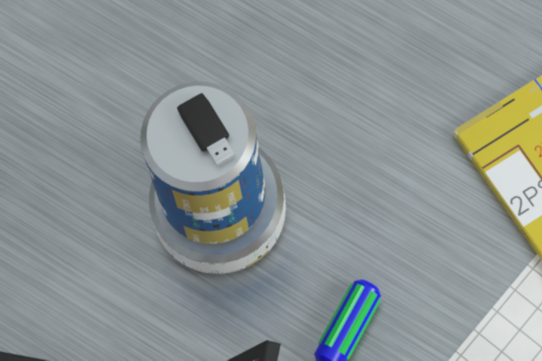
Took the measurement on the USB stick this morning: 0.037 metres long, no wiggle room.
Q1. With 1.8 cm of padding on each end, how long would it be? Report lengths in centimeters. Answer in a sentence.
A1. That would be 7.3 cm.

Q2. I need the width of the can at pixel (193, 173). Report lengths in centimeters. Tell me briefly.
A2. 5.5 cm

